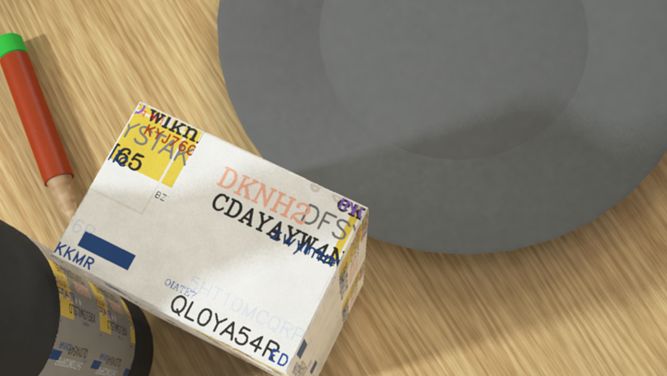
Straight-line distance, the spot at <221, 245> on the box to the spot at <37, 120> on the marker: 22 cm.
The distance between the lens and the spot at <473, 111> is 48 cm.
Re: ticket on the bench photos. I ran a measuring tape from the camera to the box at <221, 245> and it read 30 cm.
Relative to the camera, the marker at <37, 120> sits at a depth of 47.3 cm.
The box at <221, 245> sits 30 cm from the camera.
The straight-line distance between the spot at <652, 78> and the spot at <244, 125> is 22.7 cm.
